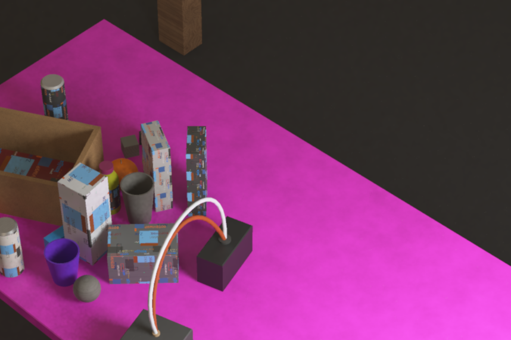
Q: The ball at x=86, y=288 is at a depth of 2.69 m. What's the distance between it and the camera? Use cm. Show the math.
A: Distance from the camera ≈ 269.0 cm (your figure)
So the depth is 269.0 cm.
